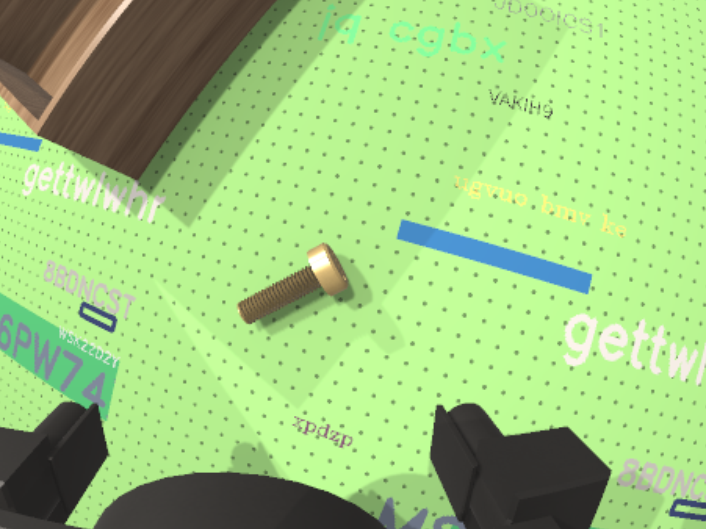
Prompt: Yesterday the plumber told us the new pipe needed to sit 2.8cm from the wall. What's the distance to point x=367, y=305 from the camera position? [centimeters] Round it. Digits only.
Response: 20

